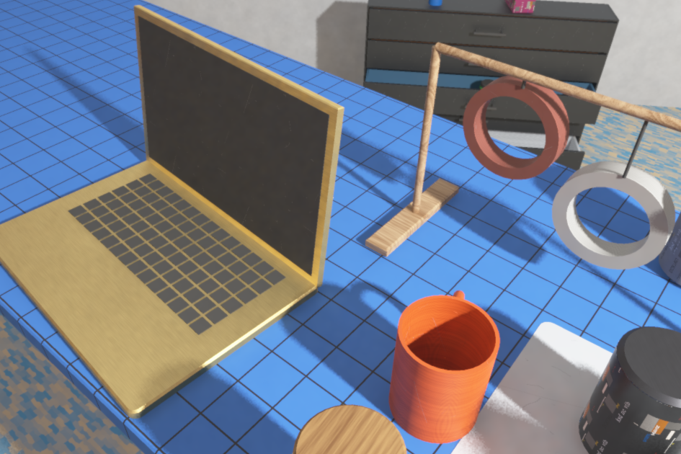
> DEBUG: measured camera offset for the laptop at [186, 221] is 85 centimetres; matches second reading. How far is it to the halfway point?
42.5 centimetres.
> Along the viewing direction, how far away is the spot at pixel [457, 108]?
Roughly 264.5 centimetres.
